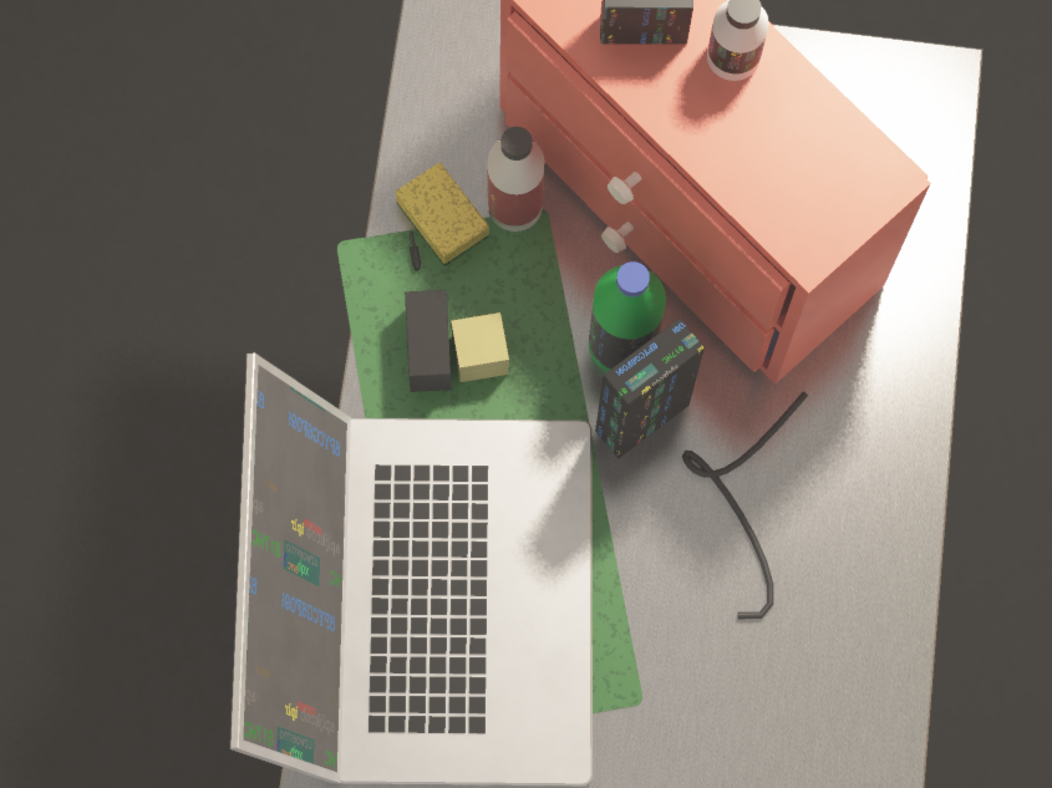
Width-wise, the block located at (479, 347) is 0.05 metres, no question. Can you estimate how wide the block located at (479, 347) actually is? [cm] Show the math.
Real size ≈ 5.0 cm (your figure)
Answer: 5.0 cm
